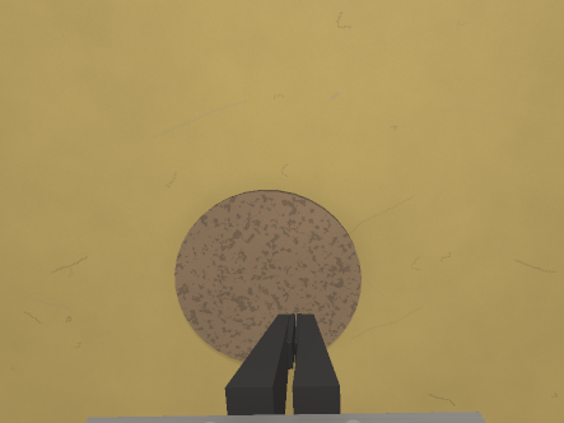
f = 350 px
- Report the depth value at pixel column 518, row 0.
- 5.2 inches
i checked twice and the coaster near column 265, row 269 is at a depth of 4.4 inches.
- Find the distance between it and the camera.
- 4.4 inches
